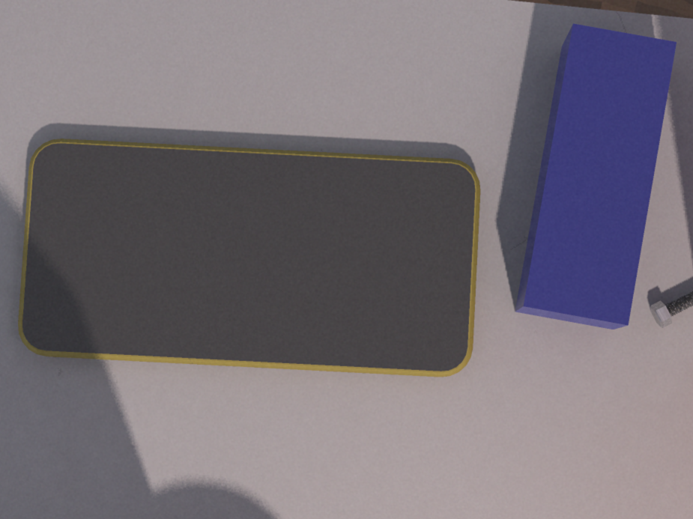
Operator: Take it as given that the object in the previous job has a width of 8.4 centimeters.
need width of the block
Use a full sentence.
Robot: The physical width of the block comes out to 3.8 centimeters.
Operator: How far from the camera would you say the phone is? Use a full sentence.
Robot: The phone is at a depth of 50.5 centimeters.
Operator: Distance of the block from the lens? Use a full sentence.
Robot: Relative to the camera, the block sits at a depth of 48.3 centimeters.
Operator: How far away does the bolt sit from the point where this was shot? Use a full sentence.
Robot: The depth of the bolt is 50.6 centimeters.
